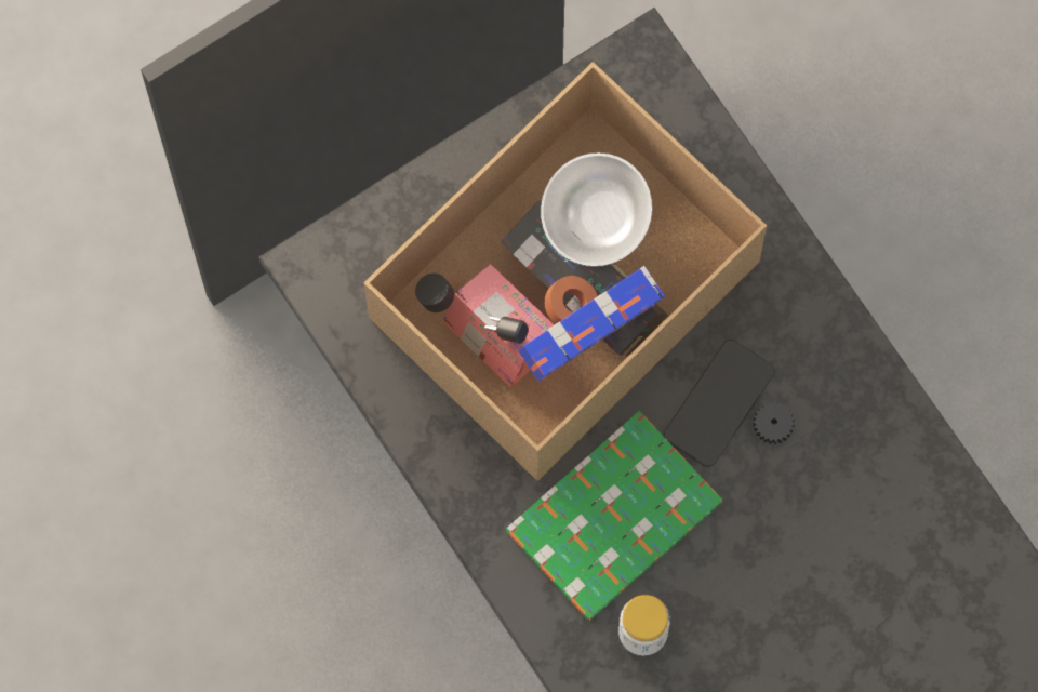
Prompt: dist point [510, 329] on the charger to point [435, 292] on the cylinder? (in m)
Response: Around 0.1 m

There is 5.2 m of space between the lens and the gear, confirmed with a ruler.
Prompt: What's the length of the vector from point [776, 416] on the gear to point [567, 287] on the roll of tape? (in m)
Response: Around 0.3 m

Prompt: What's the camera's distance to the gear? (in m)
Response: 5.2 m

